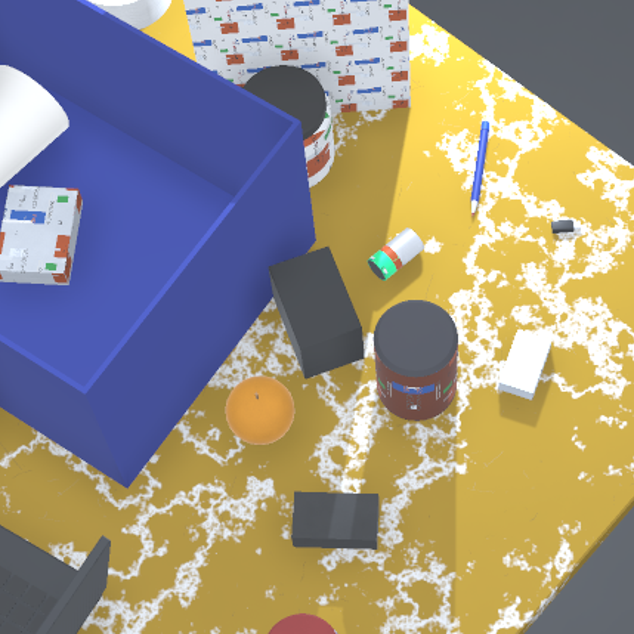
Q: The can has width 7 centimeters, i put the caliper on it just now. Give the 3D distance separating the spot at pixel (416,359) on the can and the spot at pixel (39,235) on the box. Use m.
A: Approximately 0.4 m
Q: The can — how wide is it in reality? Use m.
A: 0.07 m
